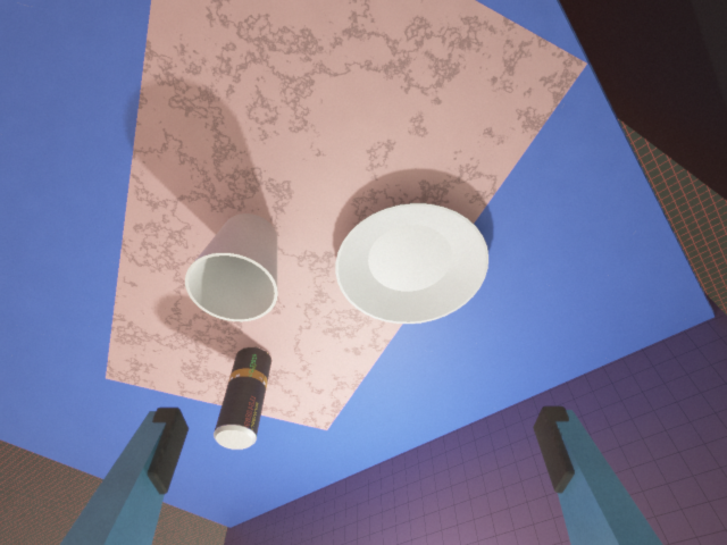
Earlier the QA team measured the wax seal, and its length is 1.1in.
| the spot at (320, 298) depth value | 23in |
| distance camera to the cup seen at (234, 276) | 20in |
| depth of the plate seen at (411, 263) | 21in |
